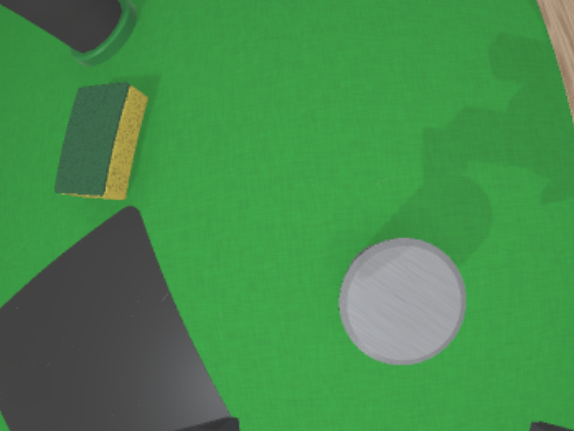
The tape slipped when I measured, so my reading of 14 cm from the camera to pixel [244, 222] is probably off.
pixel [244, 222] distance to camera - 31 cm
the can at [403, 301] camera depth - 17 cm
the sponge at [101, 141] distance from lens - 30 cm
